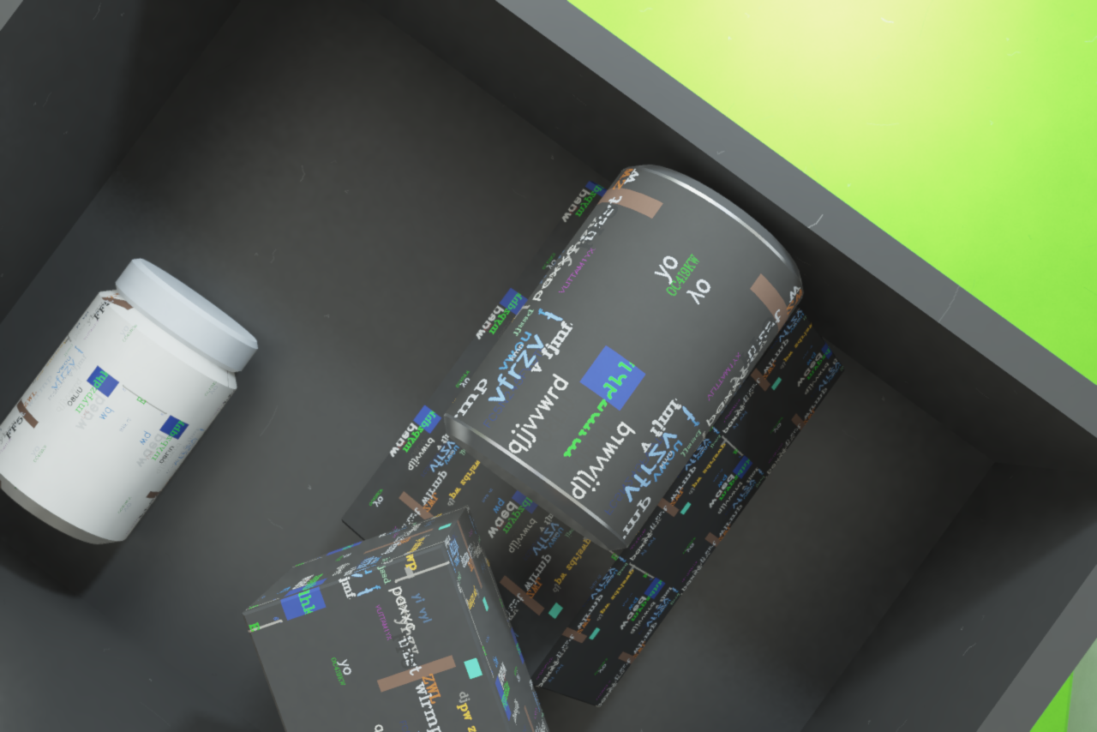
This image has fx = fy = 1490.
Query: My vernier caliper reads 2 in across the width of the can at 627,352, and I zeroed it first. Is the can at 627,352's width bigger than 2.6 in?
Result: no
